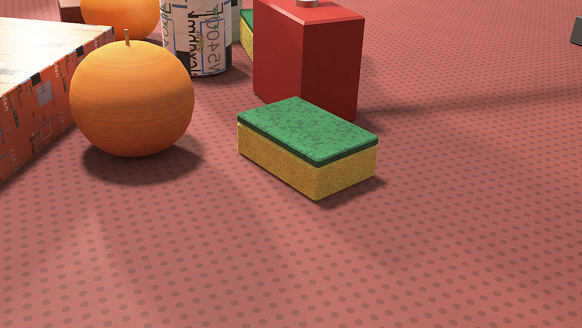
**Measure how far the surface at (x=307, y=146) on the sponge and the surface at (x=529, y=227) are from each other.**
roughly 14.4 centimeters

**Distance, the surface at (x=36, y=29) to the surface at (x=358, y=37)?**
Around 27.2 centimeters.

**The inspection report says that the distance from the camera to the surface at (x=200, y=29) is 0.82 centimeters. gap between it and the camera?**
Roughly 52.1 centimeters. The 0.82 centimeters figure must have the wrong number or unit.

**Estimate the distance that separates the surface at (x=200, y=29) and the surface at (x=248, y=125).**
Looks like 16.5 centimeters.

